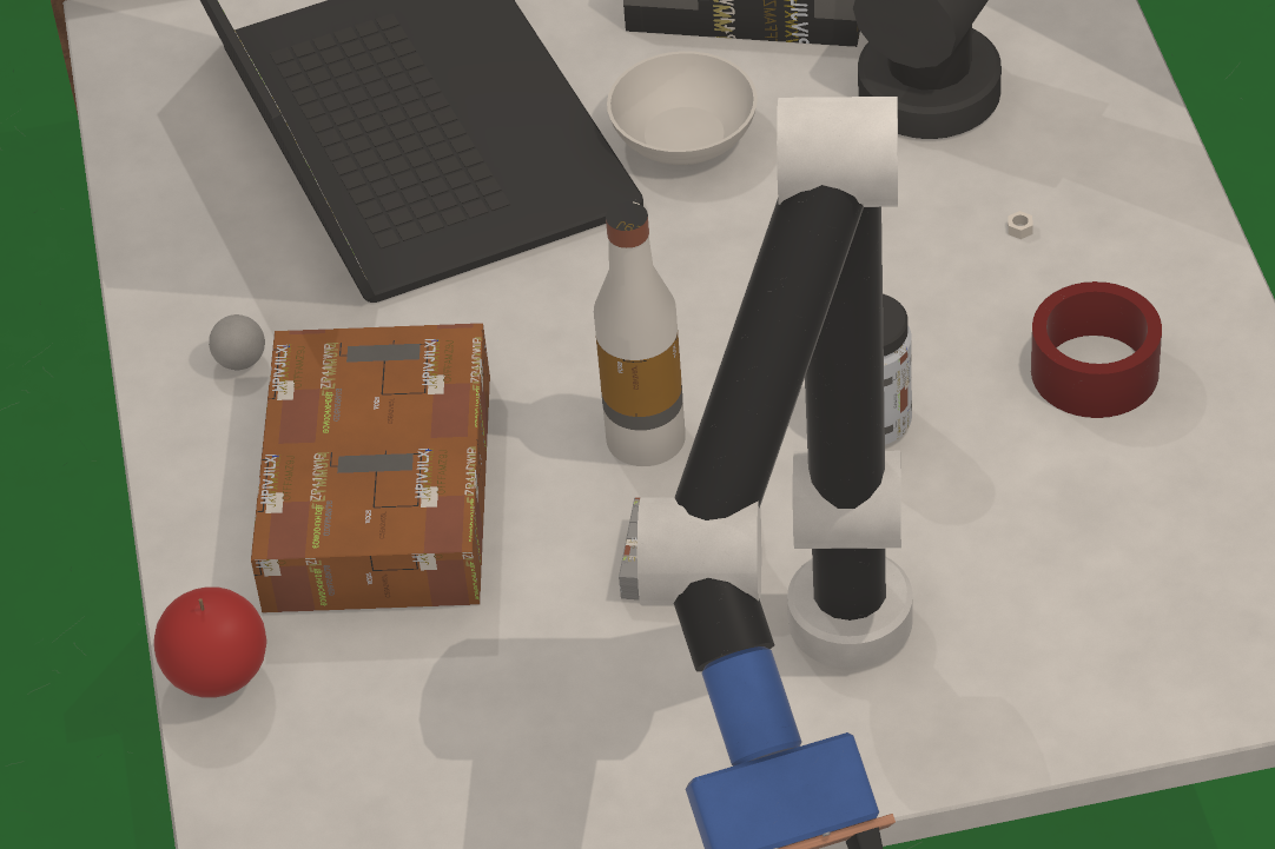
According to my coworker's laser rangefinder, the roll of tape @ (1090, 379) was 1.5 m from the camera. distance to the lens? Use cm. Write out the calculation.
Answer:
Distance ~ 150.0 cm (from the question)
Answer: 150.0 cm
